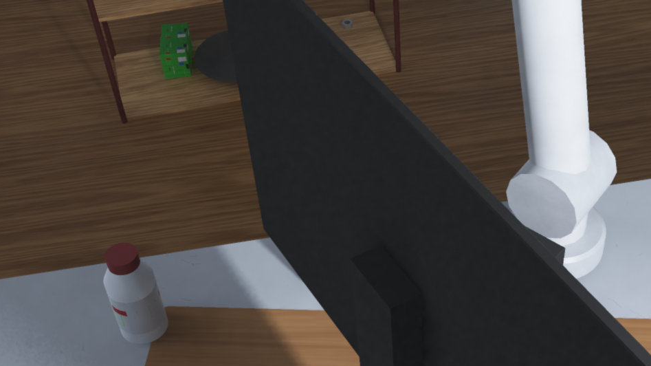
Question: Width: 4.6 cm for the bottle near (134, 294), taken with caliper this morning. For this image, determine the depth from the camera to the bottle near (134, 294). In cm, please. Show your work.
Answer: Actual size = 4.6 cm, as given
Edge pixels: (110, 300), (157, 285)
Size in the image = sqrt((157 - 110)^2 + (300 - 285)^2) = 49 px
Focal length: about 1050 px
Distance from the camera = focal length * actual size / size in the image = 1050 * 4.6 / 49 = 98.6 cm
